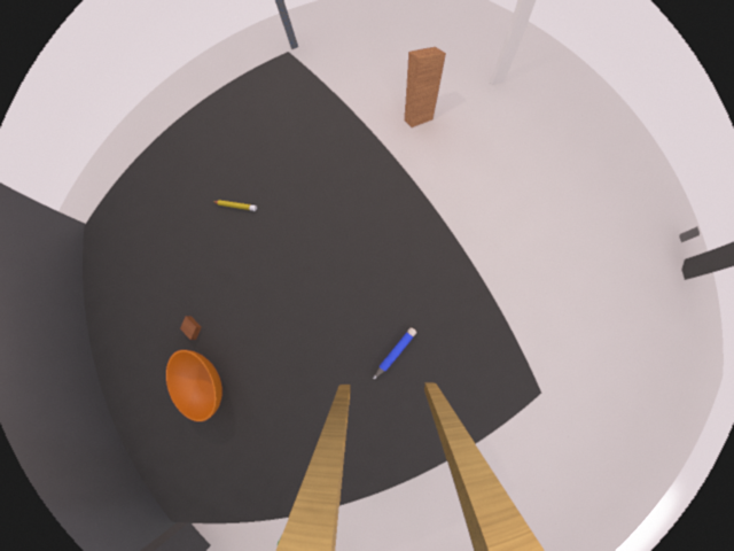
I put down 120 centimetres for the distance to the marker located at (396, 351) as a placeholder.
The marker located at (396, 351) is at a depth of 32.8 centimetres.
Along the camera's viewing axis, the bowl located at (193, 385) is 34 centimetres out.
